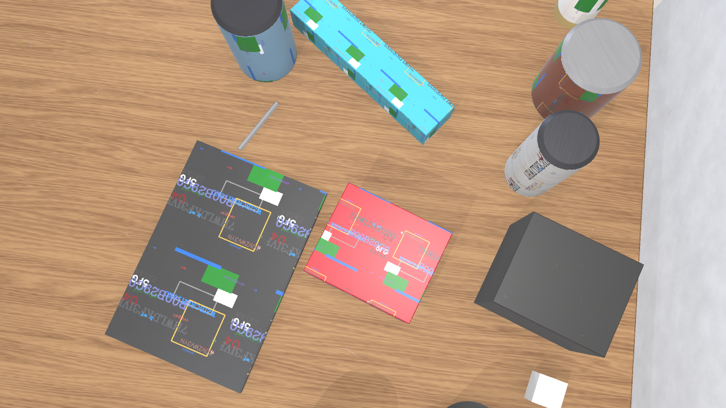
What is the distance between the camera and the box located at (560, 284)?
Estimated at 0.533 m.
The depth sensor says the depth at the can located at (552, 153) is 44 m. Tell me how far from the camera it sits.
It looks closer to 0.511 m, so I'd double-check that 44 m.
